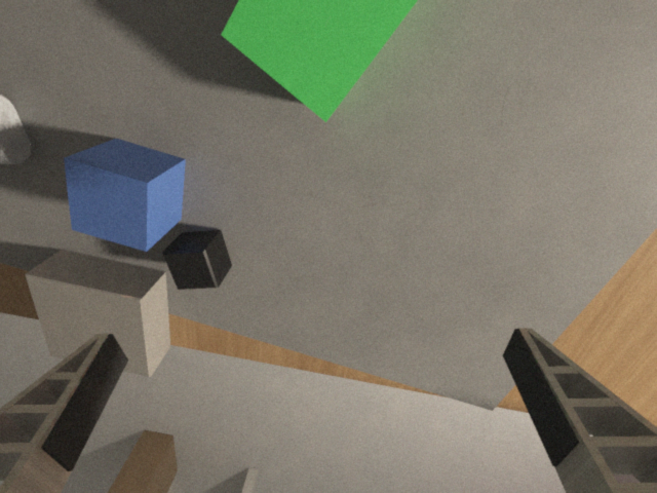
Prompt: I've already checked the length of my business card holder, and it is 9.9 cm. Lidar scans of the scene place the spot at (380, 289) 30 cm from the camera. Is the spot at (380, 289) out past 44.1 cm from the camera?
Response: No.

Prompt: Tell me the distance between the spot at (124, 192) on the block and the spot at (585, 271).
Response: Measured point to point, the spot at (124, 192) on the block and the spot at (585, 271) are 33.1 cm apart.

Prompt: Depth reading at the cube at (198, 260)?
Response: Measured from the camera, the cube at (198, 260) is 26.2 cm away.

